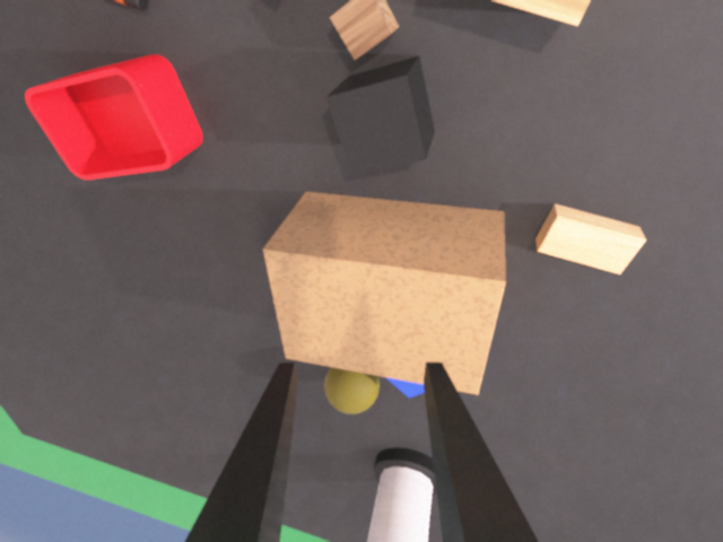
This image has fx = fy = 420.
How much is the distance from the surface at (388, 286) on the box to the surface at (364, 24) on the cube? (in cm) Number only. 15.1
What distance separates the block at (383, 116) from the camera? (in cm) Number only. 23.6
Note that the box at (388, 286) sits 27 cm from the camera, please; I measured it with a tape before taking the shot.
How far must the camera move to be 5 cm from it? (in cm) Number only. 22
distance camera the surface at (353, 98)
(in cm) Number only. 23.8
